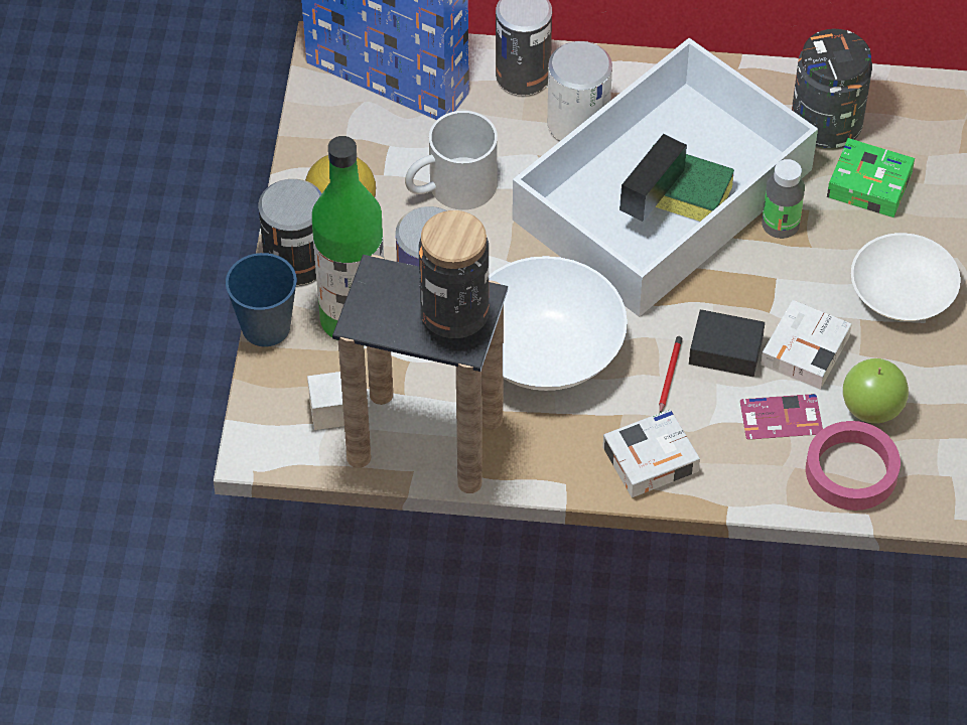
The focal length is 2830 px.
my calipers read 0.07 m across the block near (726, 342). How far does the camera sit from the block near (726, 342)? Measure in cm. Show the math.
Real size = 7.0 cm (given)
Endpoints: (693, 336), (759, 349)
Size in the image = √((759 - 693)² + (349 - 336)²) = 67 px
Distance = focal length · real size / size in the image = 2830 · 7.0 / 67 = 295.7 cm
